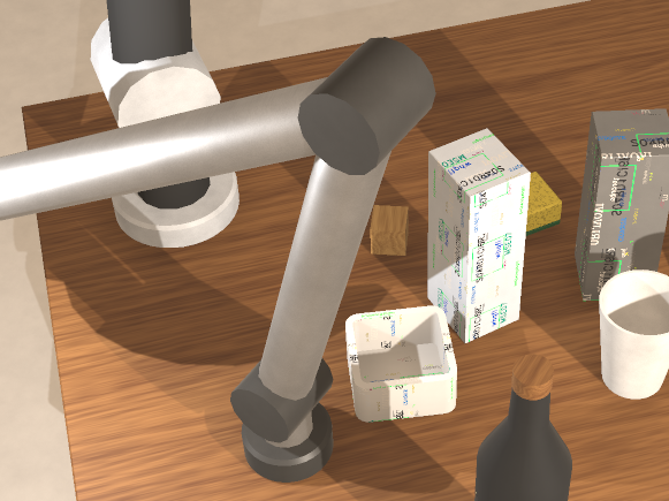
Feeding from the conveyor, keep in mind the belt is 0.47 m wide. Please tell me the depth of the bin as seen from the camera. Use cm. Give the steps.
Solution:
Actual span ~ 10.3 cm
Endpoints: (349, 369), (454, 357)
Span in the image = sqrt((454 - 349)**2 + (369 - 357)**2) = 106 px
Focal length ~ 1340 px
Depth = focal length * actual span / span in the image = 1340 * 10.3 / 106 = 130.2 cm
